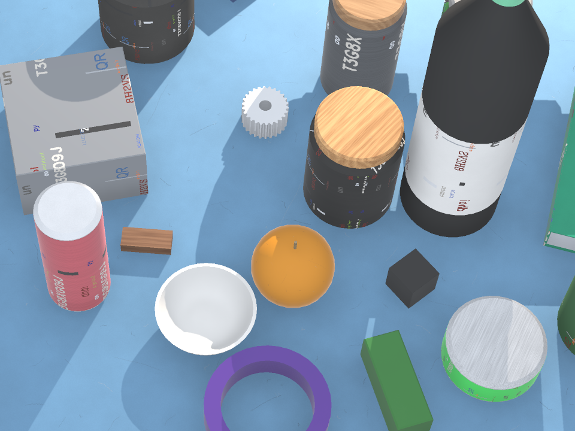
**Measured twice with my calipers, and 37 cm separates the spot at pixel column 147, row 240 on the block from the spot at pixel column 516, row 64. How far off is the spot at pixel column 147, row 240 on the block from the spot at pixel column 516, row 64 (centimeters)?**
37 cm

